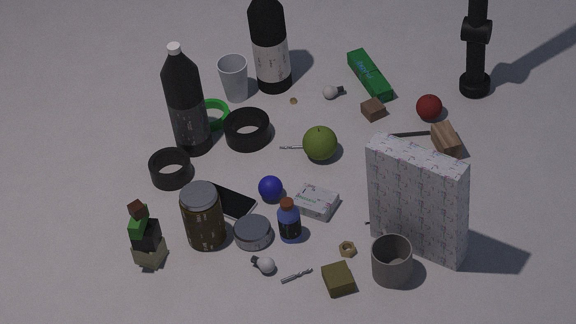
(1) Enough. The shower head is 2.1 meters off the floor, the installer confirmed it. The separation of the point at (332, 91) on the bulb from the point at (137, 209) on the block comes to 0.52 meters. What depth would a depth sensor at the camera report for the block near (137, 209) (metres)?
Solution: 1.84 meters
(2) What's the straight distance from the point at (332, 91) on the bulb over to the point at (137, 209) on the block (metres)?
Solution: 0.52 meters
